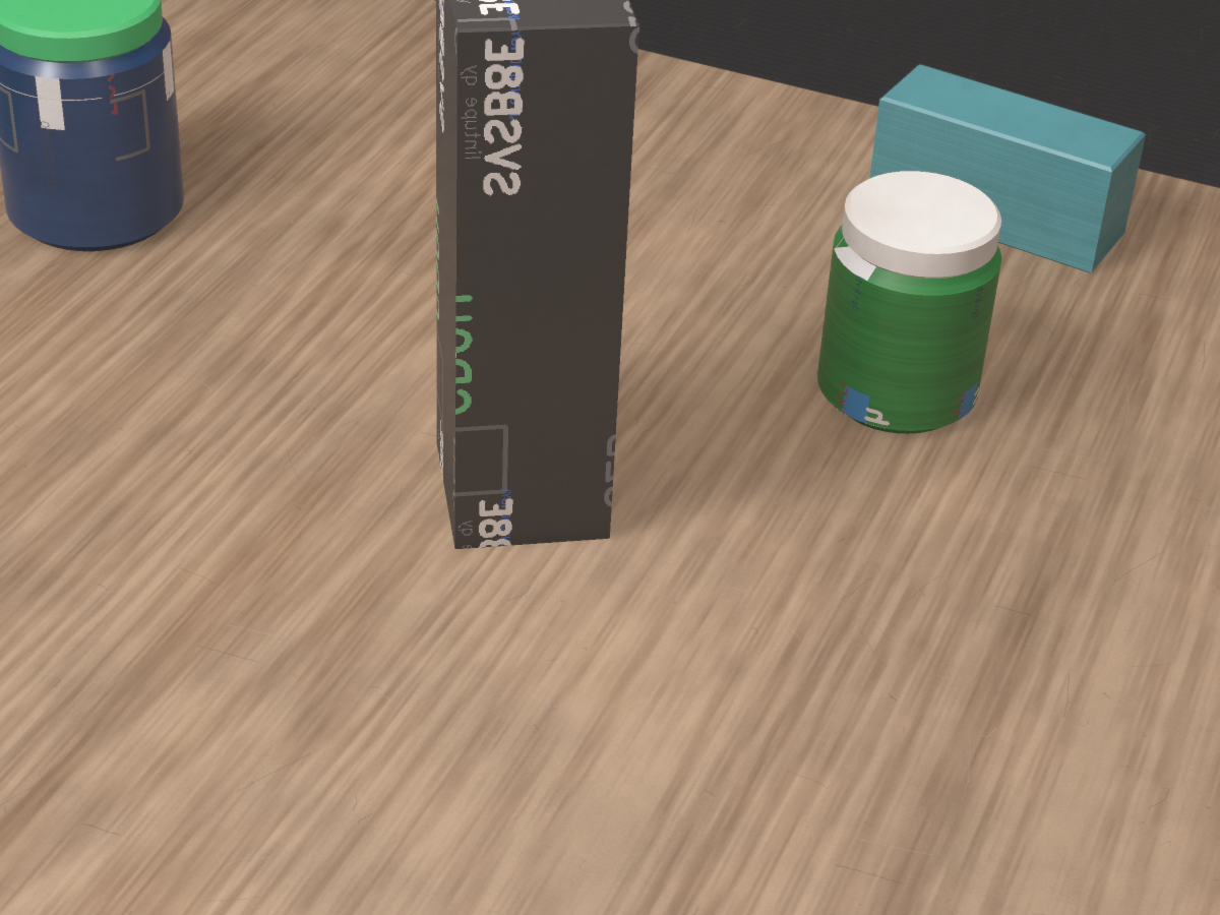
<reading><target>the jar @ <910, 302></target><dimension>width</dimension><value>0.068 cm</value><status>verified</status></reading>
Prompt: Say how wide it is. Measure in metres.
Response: That 0.068 cm doesn't fit this picture. I'd estimate 0.068 meters.

